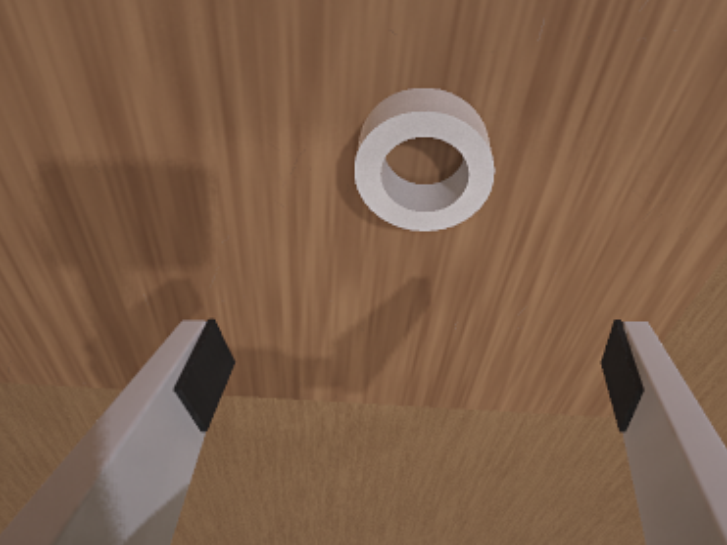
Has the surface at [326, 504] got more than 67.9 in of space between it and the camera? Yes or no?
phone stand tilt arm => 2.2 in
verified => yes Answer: yes
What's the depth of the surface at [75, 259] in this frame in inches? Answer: 9.8 in
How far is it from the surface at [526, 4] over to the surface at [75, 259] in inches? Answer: 8.6 in
